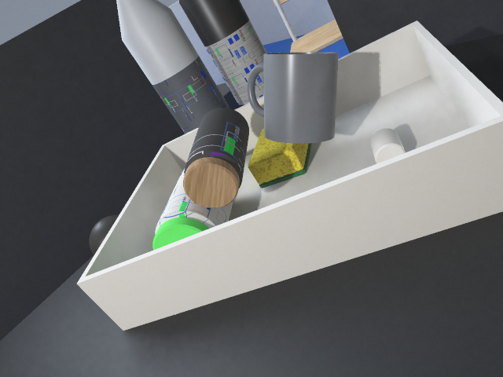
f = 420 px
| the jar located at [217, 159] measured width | 5.8 cm |
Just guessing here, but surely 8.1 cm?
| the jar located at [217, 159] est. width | 5.8 cm |
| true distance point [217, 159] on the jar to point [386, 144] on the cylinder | 16.7 cm |
